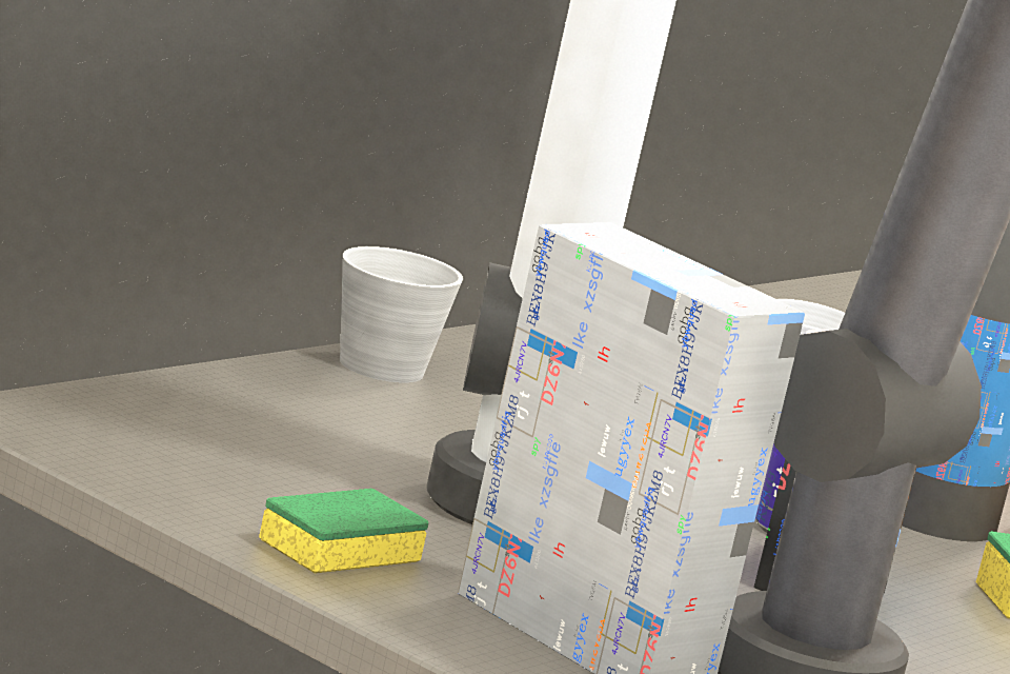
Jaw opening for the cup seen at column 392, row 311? Just about 0.07 m.
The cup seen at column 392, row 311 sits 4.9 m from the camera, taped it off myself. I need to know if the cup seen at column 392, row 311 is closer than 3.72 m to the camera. nope
